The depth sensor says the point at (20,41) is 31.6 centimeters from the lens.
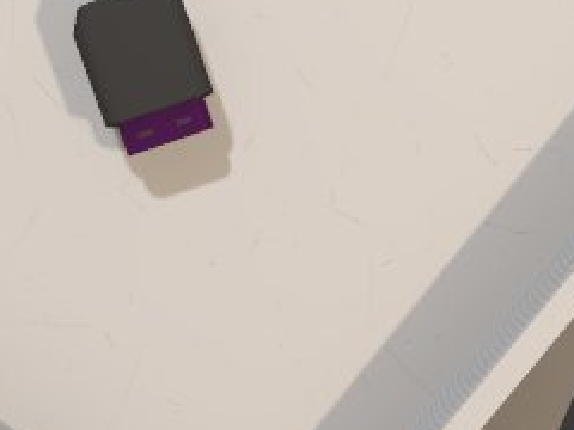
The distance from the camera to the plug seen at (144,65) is 30.1 centimeters.
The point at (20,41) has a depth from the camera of 31.6 centimeters.
